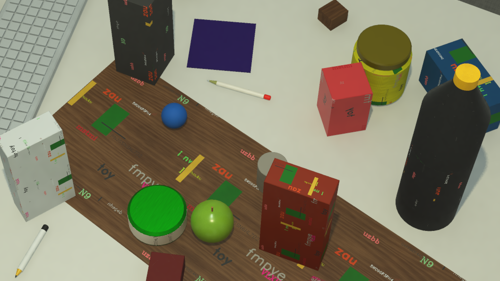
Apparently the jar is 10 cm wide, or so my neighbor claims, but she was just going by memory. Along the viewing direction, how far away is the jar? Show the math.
Physical size: about 8.6 cm
Edges: (352, 58), (408, 71)
Size in pixels = sqrt((408 - 352)^2 + (71 - 58)^2) = 57 px
Focal length: about 1020 px
Distance = focal length * physical size / size in pixels = 1020 * 8.6 / 57 = 153.9 cm
